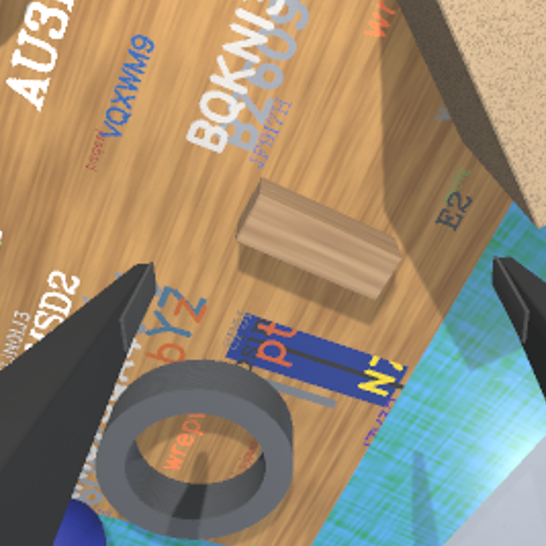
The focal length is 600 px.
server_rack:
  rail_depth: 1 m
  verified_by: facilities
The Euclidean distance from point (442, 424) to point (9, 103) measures 0.3 m.
